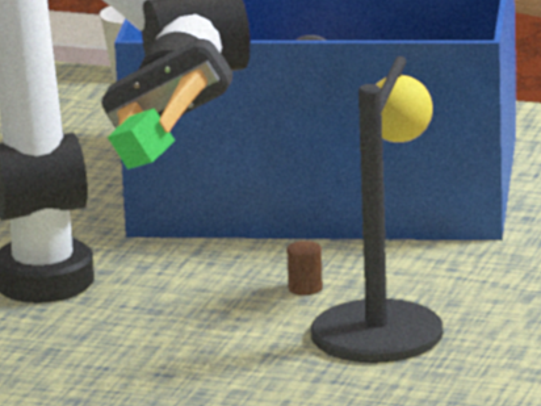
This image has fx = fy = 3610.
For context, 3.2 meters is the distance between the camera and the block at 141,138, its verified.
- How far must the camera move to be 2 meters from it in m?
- 1.2 meters.
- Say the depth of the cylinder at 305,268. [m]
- ~3.67 meters.
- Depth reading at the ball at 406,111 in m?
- ~3.59 meters.
